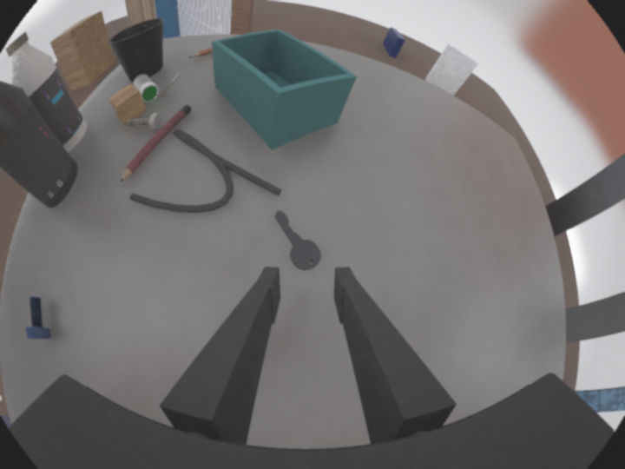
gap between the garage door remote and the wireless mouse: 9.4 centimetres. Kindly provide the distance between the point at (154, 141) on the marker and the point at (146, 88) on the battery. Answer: 10.2 centimetres
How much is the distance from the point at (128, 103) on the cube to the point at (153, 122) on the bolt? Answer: 5.7 centimetres
